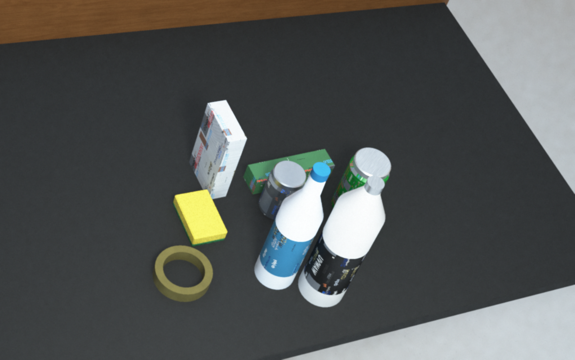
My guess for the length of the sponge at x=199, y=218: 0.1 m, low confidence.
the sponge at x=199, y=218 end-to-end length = 0.11 m.
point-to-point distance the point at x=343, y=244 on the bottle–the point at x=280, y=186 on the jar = 0.22 m.
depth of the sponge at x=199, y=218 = 1.98 m.
